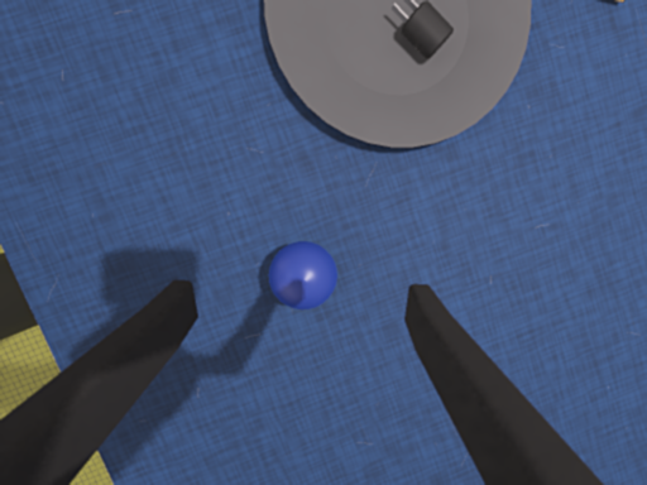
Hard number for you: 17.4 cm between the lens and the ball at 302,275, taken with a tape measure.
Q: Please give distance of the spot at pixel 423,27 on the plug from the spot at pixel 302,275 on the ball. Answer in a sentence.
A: From the spot at pixel 423,27 on the plug to the spot at pixel 302,275 on the ball it is 16.8 cm.
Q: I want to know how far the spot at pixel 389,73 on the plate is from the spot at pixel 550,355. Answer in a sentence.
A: From the spot at pixel 389,73 on the plate to the spot at pixel 550,355 it is 23.8 cm.
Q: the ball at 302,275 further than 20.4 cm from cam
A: no
